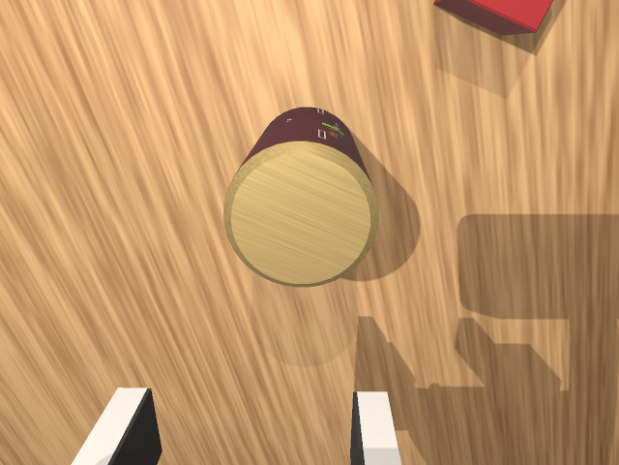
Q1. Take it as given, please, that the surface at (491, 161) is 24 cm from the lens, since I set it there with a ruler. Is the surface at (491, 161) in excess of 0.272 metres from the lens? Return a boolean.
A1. False

